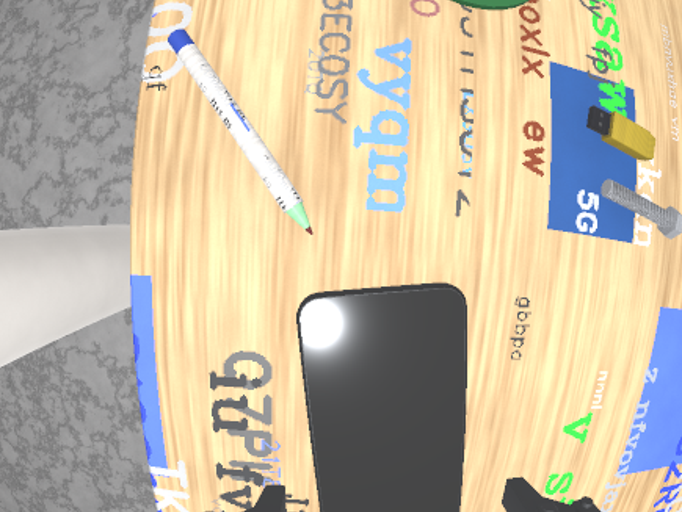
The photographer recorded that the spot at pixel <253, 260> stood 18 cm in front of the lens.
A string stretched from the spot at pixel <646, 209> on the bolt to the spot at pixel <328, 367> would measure 17.8 cm.
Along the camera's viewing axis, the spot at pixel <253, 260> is 18 cm out.
